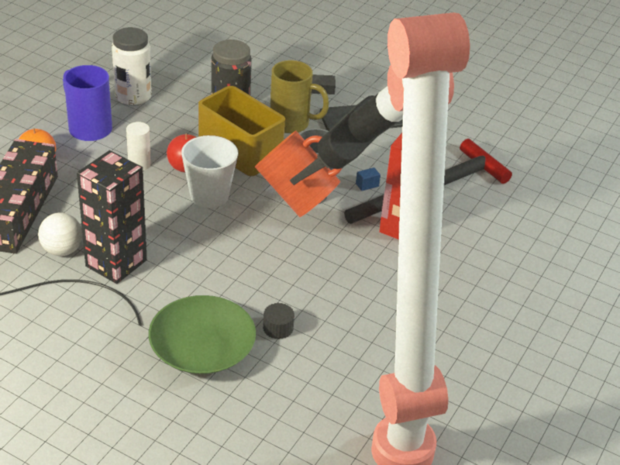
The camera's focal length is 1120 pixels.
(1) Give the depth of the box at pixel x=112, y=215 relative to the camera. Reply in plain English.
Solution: The depth of the box at pixel x=112, y=215 is 1.61 m.
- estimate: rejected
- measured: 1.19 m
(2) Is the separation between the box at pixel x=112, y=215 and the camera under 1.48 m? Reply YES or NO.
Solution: YES
